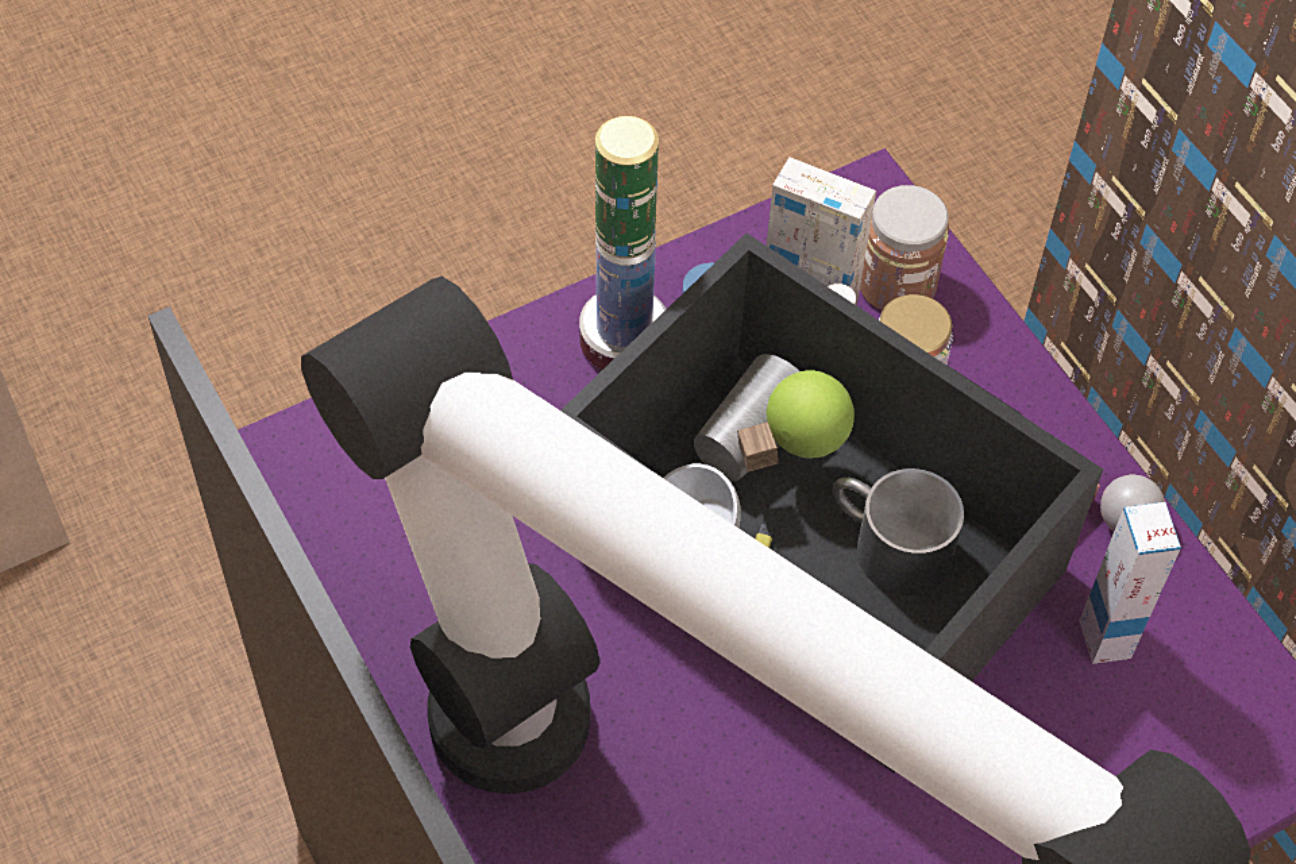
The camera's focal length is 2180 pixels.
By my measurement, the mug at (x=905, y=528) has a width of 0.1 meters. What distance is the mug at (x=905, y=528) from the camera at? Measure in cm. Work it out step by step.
True span ≈ 10.0 cm (from the question)
Opposite edges: (859, 539), (962, 524)
Apparent span = √((962 − 859)² + (539 − 524)²) = 104 px
Depth = focal length × true span / apparent span = 2180 × 10.0 / 104 = 209.6 cm
